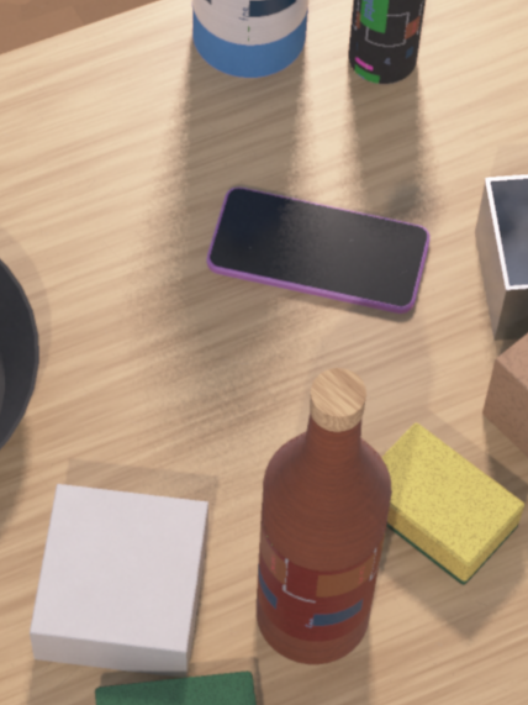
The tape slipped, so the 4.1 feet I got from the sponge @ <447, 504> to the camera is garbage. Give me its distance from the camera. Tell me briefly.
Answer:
4.7 feet from the camera.
